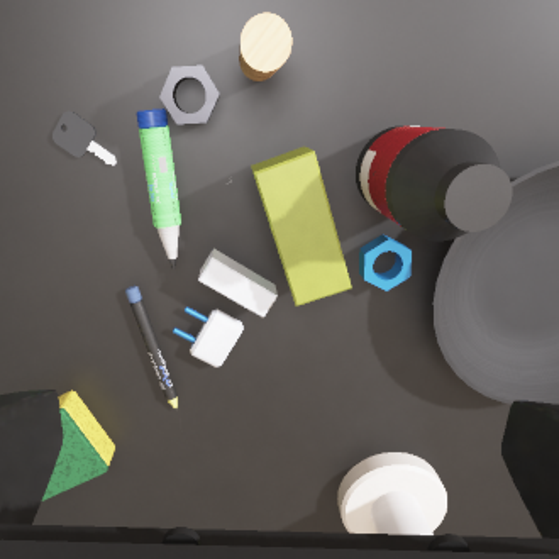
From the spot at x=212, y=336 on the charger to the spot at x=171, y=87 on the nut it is 16.8 centimetres.
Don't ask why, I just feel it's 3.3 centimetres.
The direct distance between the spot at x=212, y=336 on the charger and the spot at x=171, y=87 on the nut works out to 16.8 centimetres.
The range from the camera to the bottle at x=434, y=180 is 26.4 centimetres.
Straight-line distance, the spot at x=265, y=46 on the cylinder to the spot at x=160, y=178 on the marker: 11.2 centimetres.
